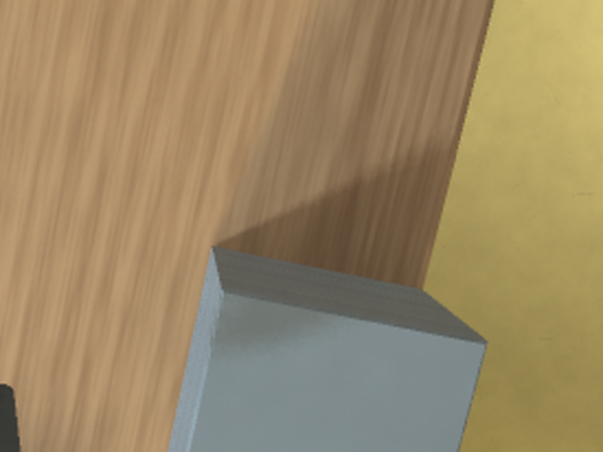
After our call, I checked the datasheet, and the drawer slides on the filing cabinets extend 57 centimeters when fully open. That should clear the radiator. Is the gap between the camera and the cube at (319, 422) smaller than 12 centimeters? No
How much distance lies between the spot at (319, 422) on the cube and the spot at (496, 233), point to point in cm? About 84 centimeters apart.
